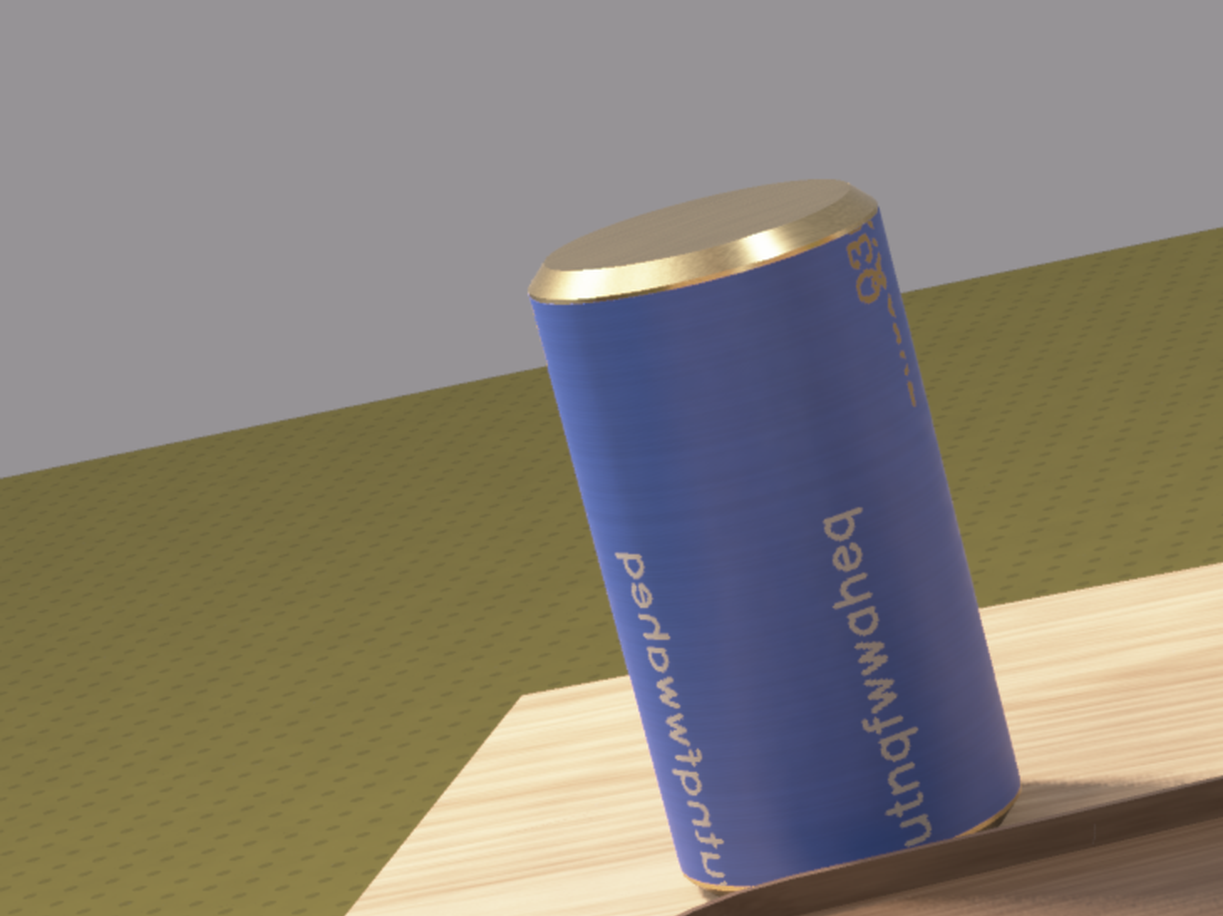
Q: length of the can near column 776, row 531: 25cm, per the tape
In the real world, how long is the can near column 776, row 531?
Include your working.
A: Physical size: about 25.0 cm (your figure)
No estimate is needed, so the answer is 25.0 cm.
